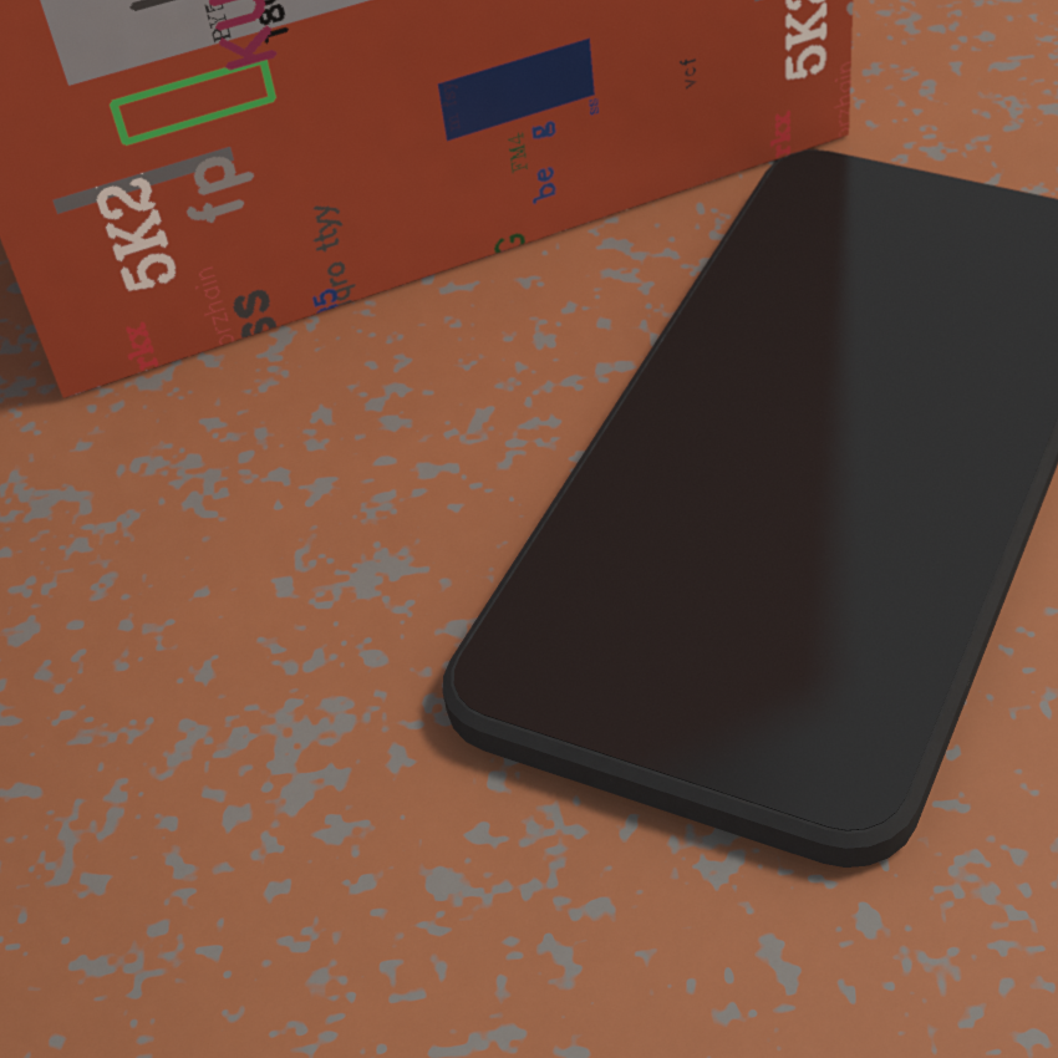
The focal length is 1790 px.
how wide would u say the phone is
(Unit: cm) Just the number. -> 7.7
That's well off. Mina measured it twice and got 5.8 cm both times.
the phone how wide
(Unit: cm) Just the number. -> 5.8
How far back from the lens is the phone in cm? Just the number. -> 22.6
